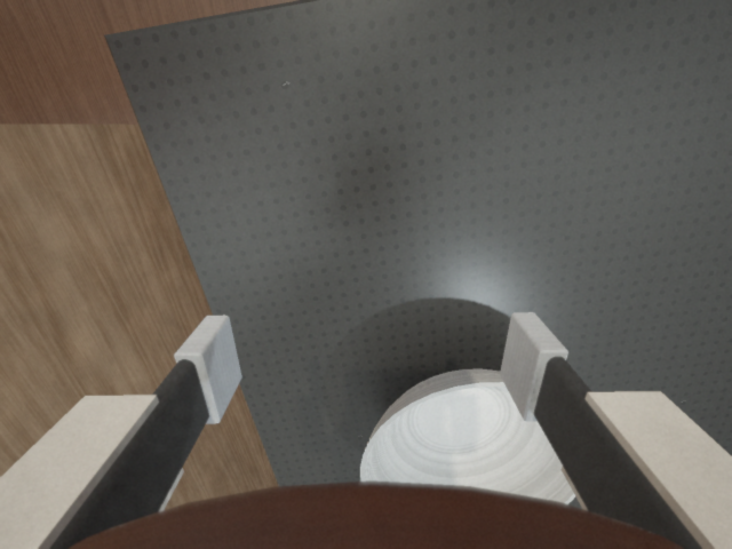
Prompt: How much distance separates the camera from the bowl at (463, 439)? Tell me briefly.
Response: About 27.2 centimeters.

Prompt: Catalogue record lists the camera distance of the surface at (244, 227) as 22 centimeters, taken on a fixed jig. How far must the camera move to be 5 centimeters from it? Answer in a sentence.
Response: That would be 17 centimeters.

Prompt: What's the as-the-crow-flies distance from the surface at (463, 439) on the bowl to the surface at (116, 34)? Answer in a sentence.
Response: I get 37.2 centimeters.

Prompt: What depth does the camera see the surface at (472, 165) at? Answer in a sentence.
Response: That's 20.5 centimeters.

